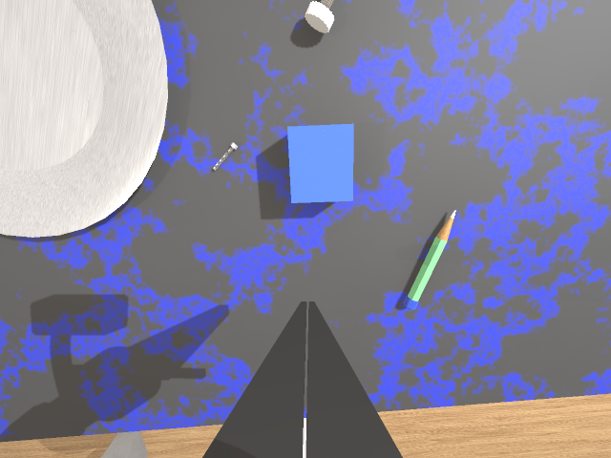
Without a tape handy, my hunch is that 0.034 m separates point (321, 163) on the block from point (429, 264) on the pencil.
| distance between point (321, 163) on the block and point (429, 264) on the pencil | 0.13 m |
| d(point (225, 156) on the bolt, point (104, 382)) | 0.274 m |
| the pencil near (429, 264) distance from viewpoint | 0.227 m |
